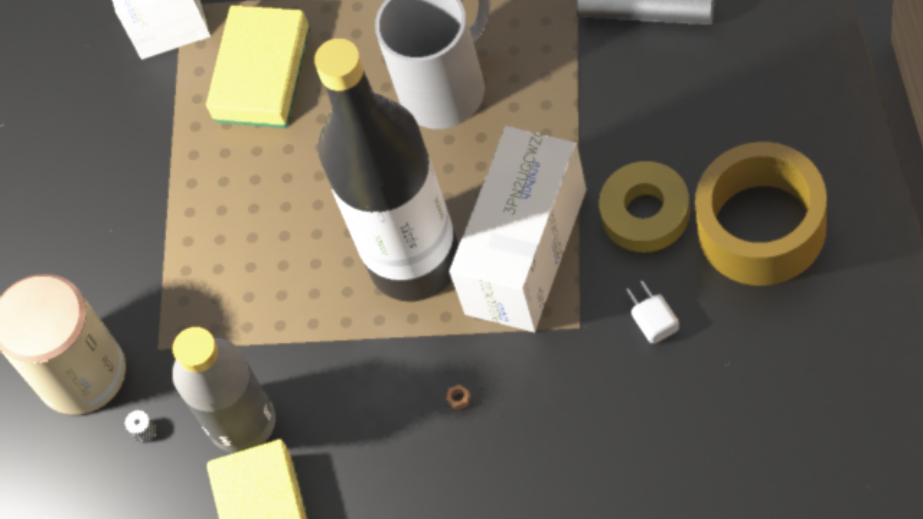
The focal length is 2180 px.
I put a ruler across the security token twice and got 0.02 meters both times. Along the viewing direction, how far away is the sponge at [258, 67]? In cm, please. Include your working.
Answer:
Real span ≈ 6.9 cm
Opposite edges: (219, 57), (299, 75)
Span in the image = √((299 - 219)² + (75 - 57)²) = 82 px
Depth = focal length × real span / span in the image = 2180 × 6.9 / 82 = 183.4 cm
